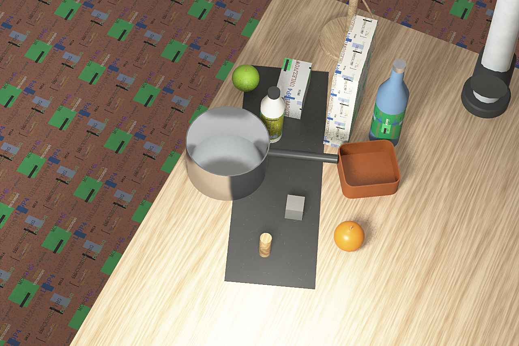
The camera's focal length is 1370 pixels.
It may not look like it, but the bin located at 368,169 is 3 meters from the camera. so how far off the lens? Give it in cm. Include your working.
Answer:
Depth = 300.0 cm (as stated)
There's nothing to calculate: the depth is 300.0 cm.
